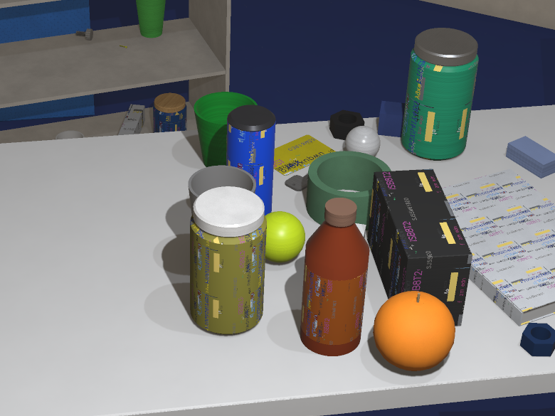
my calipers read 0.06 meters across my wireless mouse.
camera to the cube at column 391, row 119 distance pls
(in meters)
The cube at column 391, row 119 sits about 1.61 meters away.
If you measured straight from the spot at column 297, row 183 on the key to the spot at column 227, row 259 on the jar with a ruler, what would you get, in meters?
Close to 0.31 meters.
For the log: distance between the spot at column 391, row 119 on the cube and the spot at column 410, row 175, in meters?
Roughly 0.24 meters.
